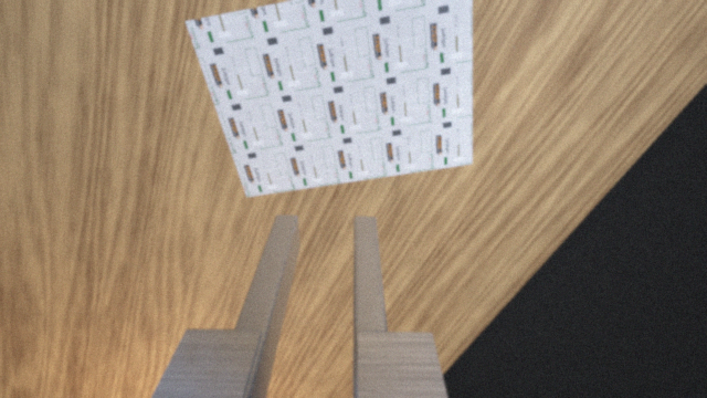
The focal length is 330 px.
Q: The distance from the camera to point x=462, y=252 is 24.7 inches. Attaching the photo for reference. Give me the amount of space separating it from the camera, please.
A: The depth of point x=462, y=252 is 24.7 inches.
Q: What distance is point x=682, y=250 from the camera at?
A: The distance between the lens and point x=682, y=250 is 78.8 inches.
